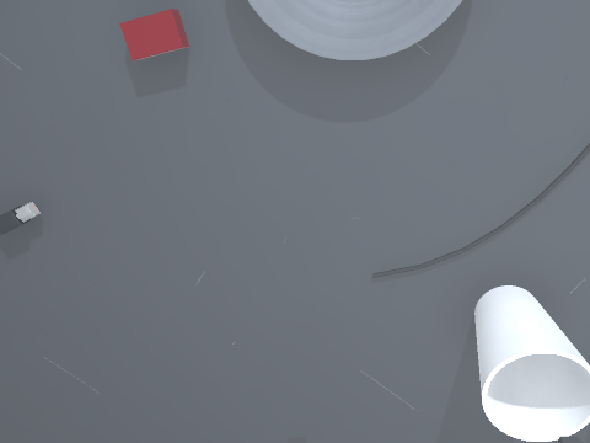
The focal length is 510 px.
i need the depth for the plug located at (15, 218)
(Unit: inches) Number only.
17.3
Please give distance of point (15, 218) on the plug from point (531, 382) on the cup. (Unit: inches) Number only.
17.1
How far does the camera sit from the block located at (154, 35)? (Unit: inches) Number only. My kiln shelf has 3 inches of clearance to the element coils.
14.3
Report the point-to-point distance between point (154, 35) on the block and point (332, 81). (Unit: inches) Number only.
5.1
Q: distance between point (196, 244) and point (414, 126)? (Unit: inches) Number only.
8.1
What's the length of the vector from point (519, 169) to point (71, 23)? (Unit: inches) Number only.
13.7
